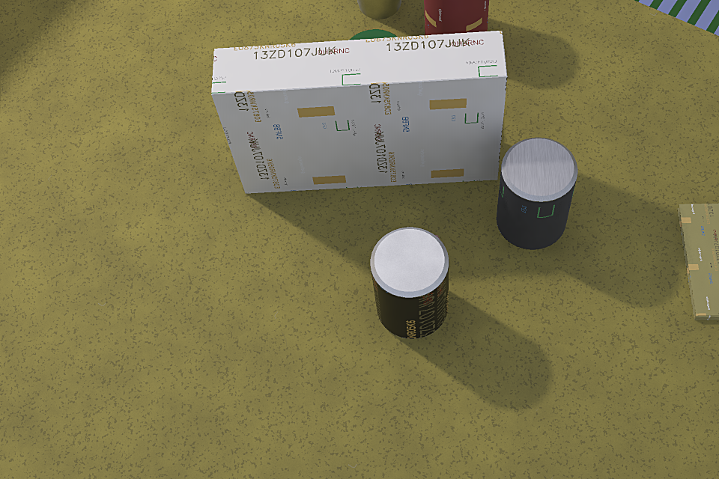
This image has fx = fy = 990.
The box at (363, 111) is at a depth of 97 centimetres.
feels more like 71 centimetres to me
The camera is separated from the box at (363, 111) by 97 centimetres.
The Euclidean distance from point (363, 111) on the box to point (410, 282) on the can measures 18 centimetres.
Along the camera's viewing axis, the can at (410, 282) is 92 centimetres out.
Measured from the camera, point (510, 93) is 115 centimetres away.
